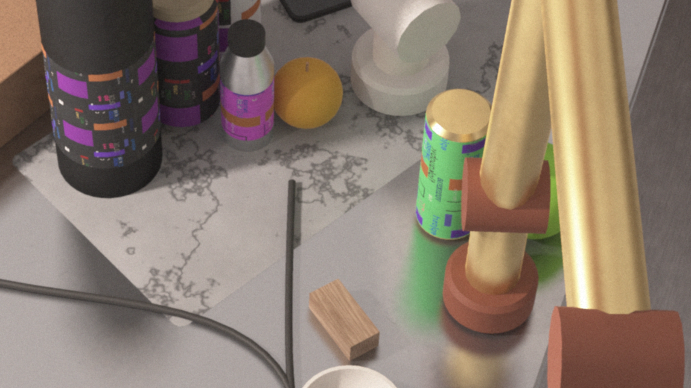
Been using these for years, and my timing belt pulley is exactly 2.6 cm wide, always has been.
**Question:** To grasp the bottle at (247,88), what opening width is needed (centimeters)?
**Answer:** I'd put it at 4 cm.

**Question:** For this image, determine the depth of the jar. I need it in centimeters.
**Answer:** Approximately 152 cm.

